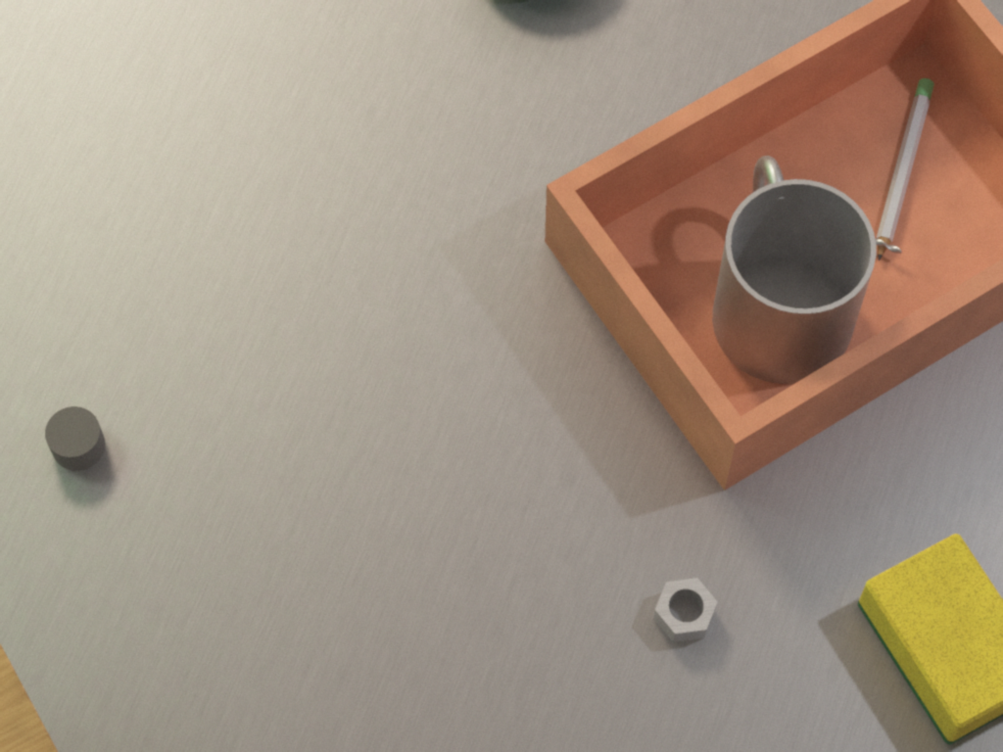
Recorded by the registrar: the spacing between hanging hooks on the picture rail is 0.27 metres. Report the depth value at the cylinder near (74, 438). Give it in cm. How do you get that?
Actual size ~ 3.2 cm
Opposite edges: (50, 450), (100, 427)
Size in the image = sqrt((100 - 50)**2 + (450 - 427)**2) = 55 px
Focal length ~ 2400 px
Distance = focal length * actual size / size in the image = 2400 * 3.2 / 55 = 139.6 cm
